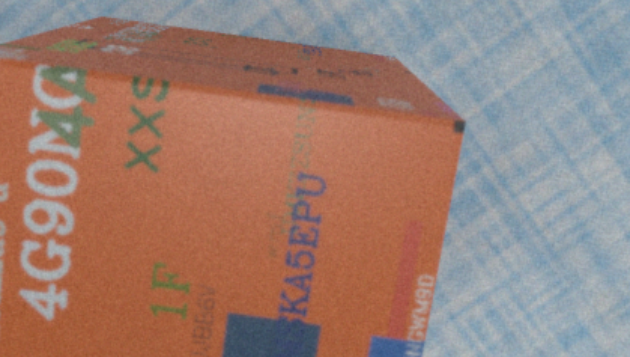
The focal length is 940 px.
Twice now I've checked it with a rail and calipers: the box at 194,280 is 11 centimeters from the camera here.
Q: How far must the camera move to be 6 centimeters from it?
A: 5 centimeters.
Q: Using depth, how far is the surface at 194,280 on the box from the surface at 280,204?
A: Approx. 1.4 centimeters.
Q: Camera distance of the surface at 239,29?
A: Approx. 18.1 centimeters.
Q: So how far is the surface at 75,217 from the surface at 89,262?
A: Approx. 0.6 centimeters.
